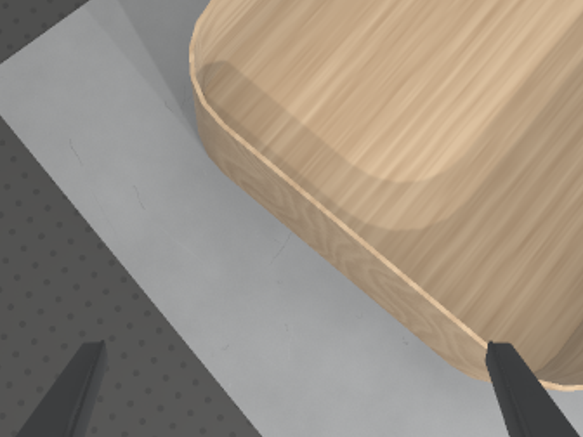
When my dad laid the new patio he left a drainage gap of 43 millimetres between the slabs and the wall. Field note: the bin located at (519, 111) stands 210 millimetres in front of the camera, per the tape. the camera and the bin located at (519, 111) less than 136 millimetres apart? No
